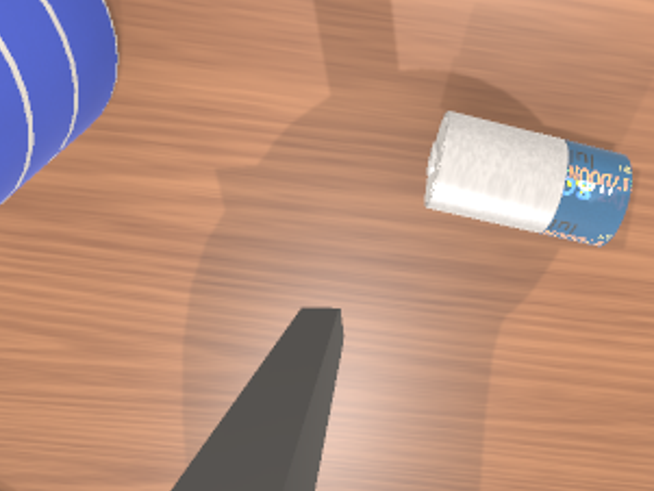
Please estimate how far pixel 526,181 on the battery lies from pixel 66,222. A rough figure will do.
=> 14 centimeters
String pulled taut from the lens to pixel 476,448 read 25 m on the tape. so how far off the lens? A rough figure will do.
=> 25 m can't be right. It looks like about 25 centimeters.
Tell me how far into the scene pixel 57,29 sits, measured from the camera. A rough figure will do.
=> 15 centimeters
